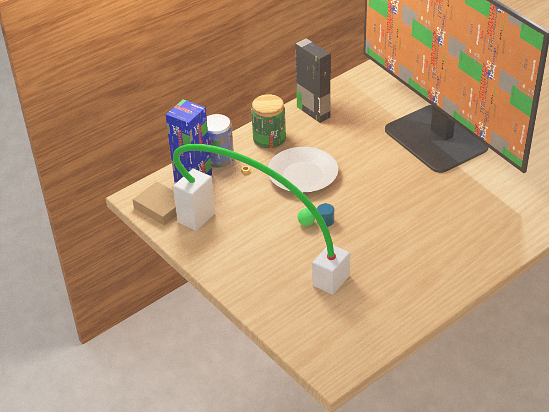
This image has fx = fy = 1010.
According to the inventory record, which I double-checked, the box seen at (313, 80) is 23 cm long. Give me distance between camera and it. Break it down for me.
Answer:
Physical size: about 23.0 cm (given)
Opposite edges: (313, 42), (313, 118)
Size in the image = 118 - 42 = 76 px
Distance = focal length * physical size / size in the image = 1010 * 23.0 / 76 = 305.7 cm
